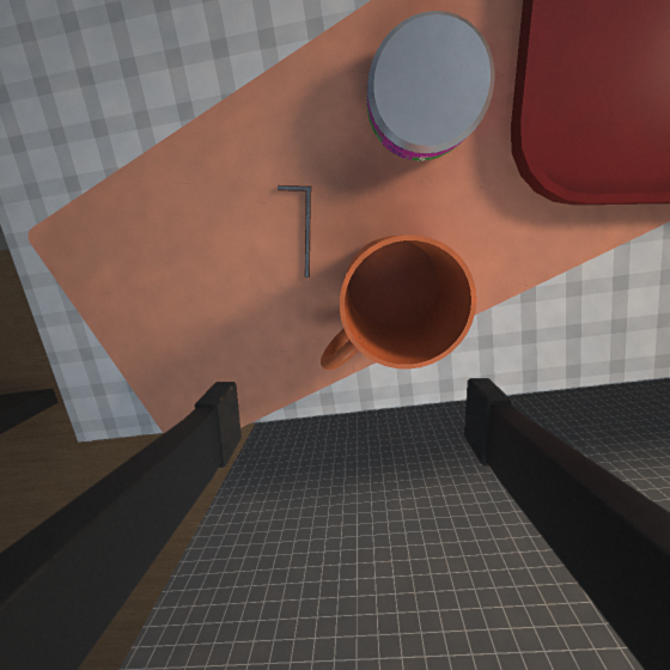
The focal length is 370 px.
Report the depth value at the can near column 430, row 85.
0.247m
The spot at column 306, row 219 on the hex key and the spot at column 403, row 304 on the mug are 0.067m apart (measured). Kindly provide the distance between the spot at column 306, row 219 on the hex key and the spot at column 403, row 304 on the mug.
0.067m
